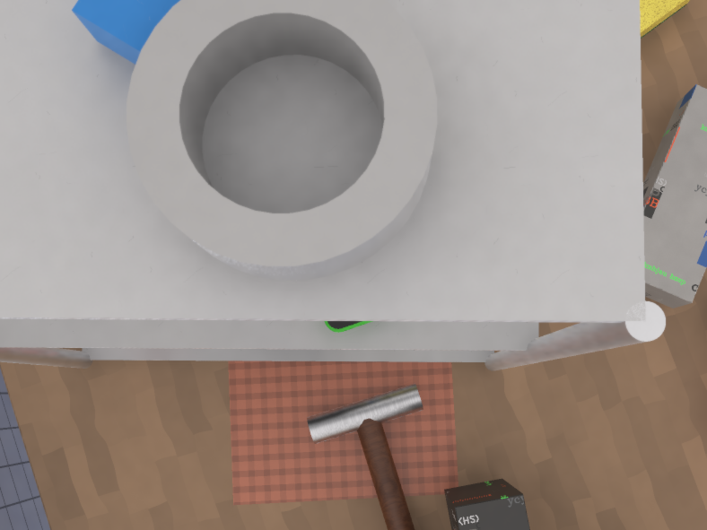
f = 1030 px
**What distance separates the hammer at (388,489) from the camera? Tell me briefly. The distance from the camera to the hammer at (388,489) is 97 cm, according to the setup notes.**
It's 97 cm away.

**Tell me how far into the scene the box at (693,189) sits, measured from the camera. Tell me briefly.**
It's 95.7 cm away.

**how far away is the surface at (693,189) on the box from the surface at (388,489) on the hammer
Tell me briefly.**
I get 40.2 cm.

